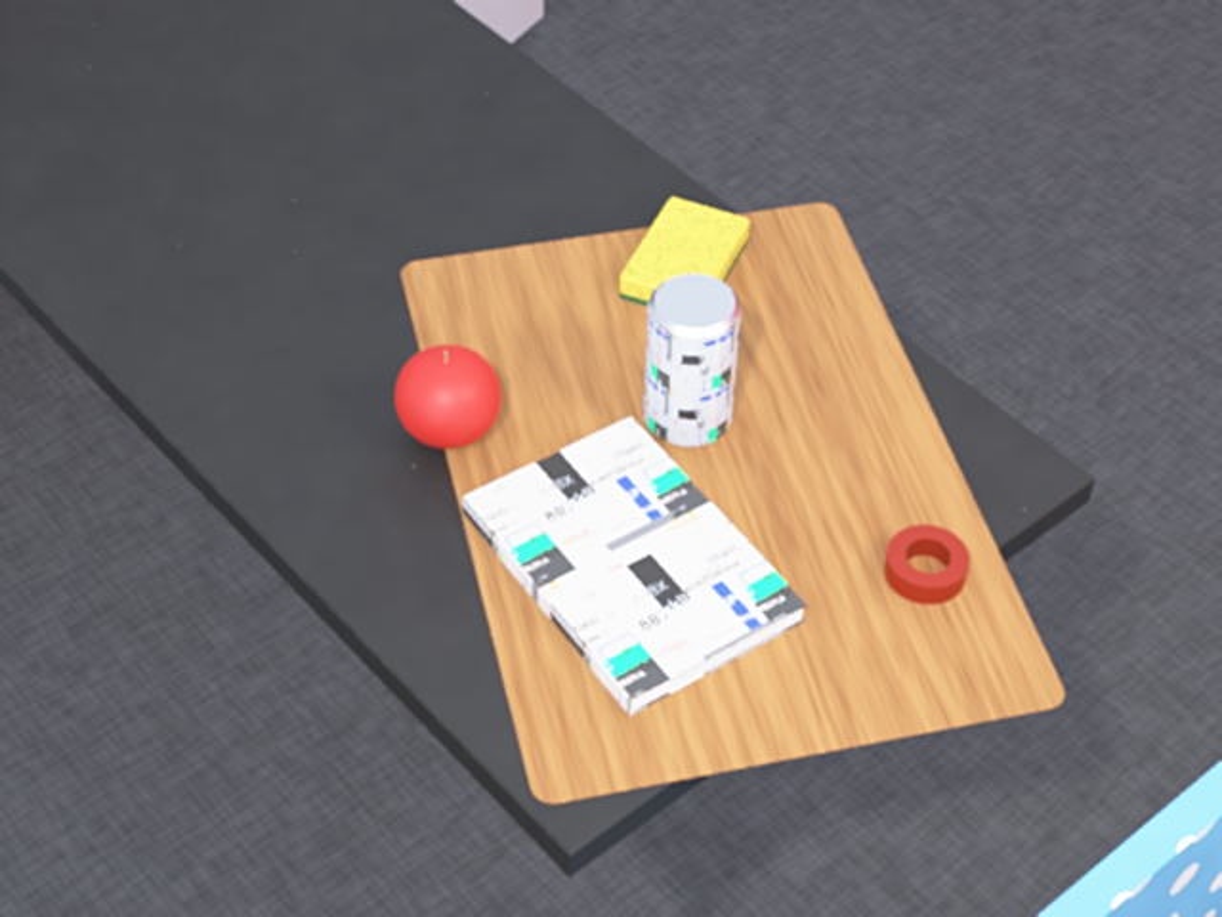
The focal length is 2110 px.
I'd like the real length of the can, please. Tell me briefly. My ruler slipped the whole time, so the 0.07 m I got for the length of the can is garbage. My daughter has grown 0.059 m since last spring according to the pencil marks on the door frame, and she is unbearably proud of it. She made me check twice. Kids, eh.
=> Estimated 0.13 m.
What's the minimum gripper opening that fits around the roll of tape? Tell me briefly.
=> 0.06 m wide.
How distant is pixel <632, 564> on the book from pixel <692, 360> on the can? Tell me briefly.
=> I'd say 0.15 m.
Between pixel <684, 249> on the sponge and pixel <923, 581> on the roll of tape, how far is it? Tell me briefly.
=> Around 0.37 m.
